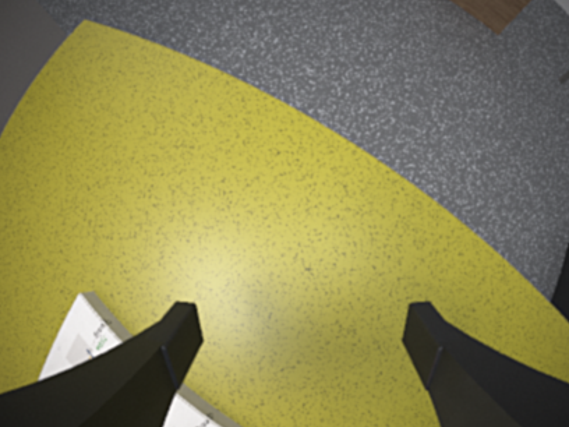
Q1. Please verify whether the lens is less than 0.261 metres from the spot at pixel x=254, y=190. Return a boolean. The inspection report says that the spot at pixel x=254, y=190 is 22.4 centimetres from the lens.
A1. True.

